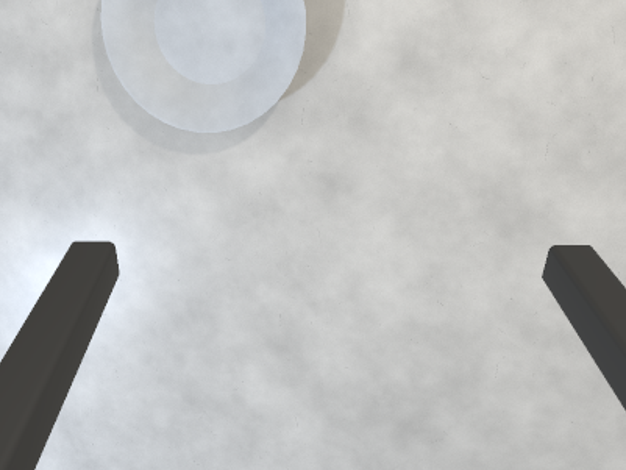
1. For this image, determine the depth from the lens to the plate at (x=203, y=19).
41.6 cm
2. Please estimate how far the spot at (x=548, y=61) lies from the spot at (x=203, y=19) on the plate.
25 cm
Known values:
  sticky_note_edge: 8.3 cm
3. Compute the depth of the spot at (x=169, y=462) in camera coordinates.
57.6 cm
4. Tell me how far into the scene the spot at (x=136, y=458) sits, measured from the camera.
58.4 cm
